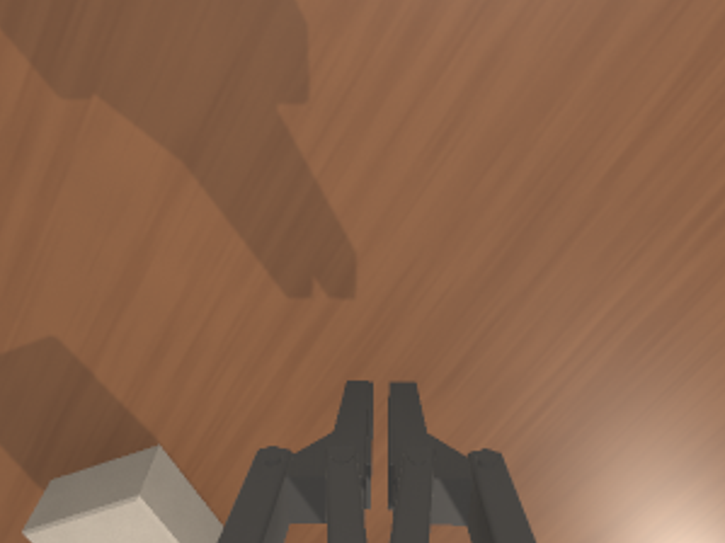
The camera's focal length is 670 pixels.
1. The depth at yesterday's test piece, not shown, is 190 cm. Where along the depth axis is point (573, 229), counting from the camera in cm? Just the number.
16.4
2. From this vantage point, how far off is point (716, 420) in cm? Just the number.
19.4
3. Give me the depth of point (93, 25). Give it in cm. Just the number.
14.4
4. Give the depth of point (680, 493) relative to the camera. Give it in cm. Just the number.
21
